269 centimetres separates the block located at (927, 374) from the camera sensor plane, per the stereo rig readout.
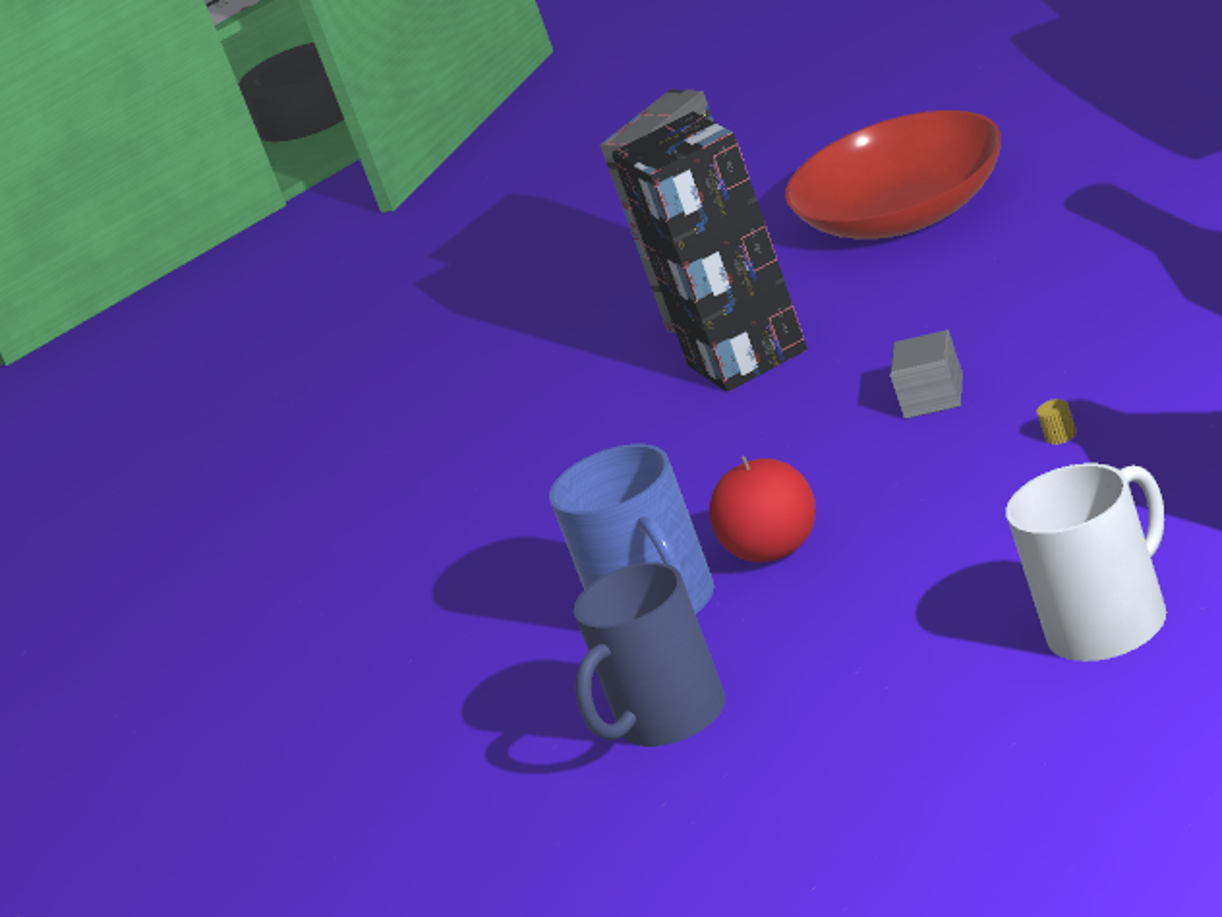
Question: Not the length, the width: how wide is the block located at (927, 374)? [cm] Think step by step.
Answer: Distance from the camera = 269.0 cm (your figure)
Edge pixels: (894, 381), (960, 366)
Span in pixels = sqrt((960 - 894)^2 + (381 - 366)^2) = 68 px
Focal length: about 3740 px
Real span = distance from the camera * span in pixels / focal length = 269.0 * 68 / 3740 = 4.9 cm
